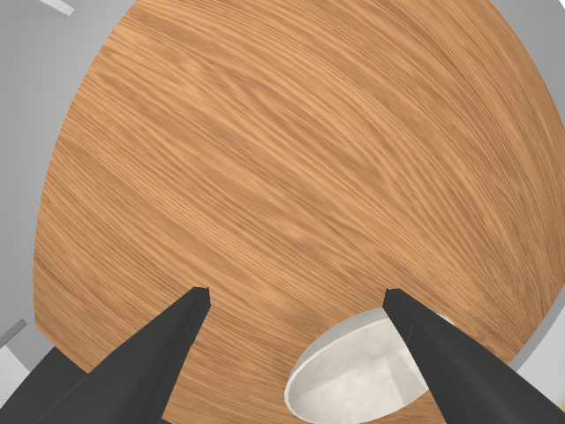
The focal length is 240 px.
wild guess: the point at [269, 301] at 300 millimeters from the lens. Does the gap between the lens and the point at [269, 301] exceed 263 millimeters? no
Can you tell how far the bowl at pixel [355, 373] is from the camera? I'd estimate 216 millimeters.
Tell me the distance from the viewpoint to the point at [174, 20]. Maybe 135 millimeters.
